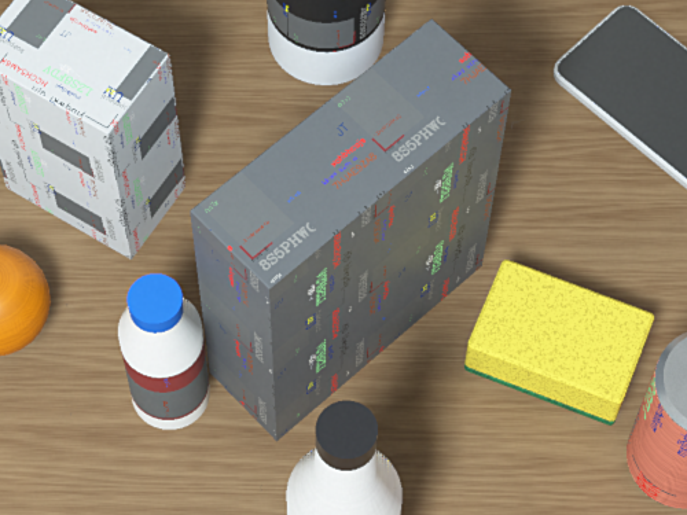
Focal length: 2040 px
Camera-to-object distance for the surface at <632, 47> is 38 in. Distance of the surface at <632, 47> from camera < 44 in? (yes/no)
Yes
